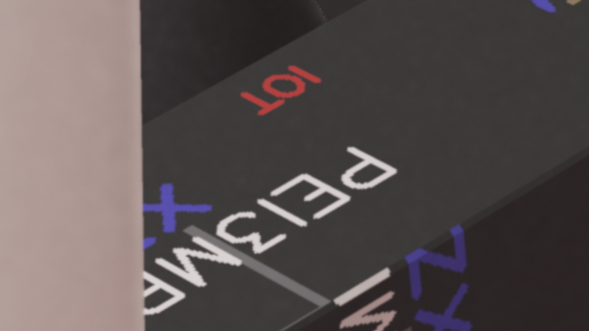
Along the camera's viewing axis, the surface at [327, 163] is 69 cm out.
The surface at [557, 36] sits 72 cm from the camera.
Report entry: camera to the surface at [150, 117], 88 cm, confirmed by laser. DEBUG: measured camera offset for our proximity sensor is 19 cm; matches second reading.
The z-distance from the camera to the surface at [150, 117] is 88 cm.
